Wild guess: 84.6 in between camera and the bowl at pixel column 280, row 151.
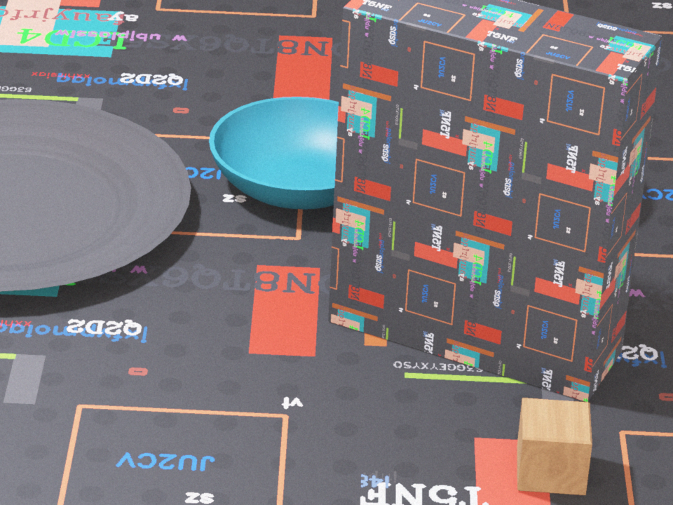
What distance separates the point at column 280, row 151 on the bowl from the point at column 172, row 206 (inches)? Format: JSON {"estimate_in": 4.3}
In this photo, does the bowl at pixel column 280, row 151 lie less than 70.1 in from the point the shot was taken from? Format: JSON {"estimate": true}
